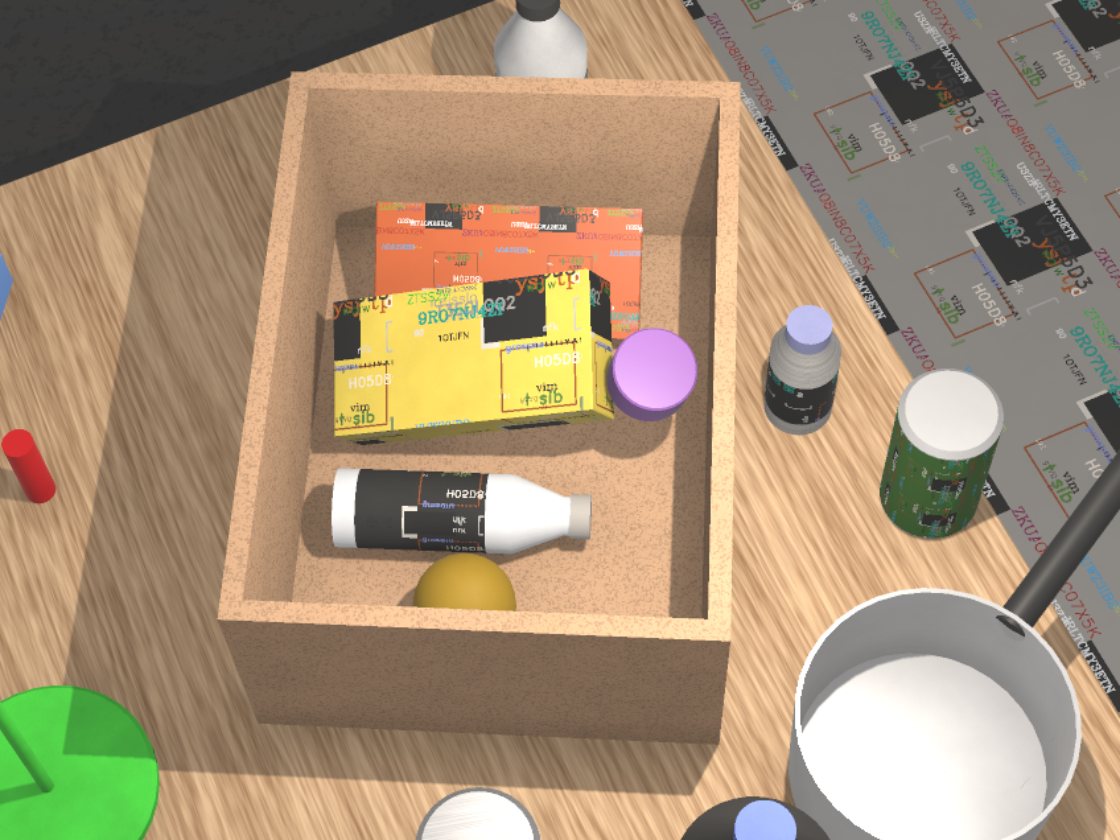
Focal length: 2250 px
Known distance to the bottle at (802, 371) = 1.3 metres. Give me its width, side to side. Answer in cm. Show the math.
Distance = 130.0 cm (given)
Opposite edges: (769, 365), (838, 374)
Apparent size = √((838 - 769)² + (374 - 365)²) = 70 px
Physical size = distance · apparent size / focal length = 130.0 · 70 / 2250 = 4.0 cm
